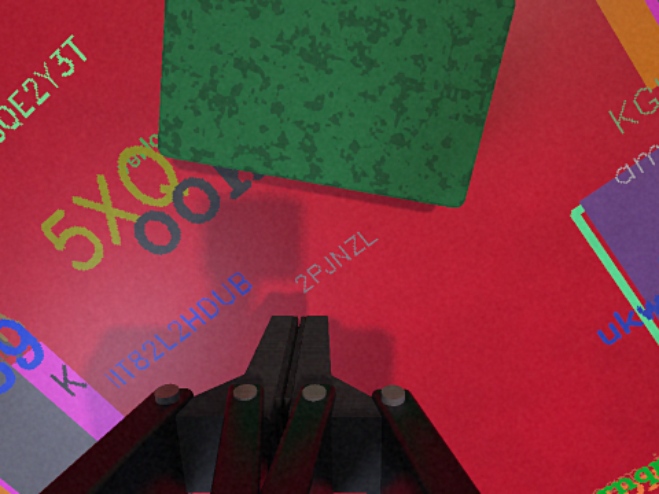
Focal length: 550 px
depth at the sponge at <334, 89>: 6.2 in
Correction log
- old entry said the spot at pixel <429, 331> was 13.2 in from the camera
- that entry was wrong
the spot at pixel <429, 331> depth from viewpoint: 8.8 in
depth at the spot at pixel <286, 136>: 6.5 in
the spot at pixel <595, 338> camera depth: 8.6 in
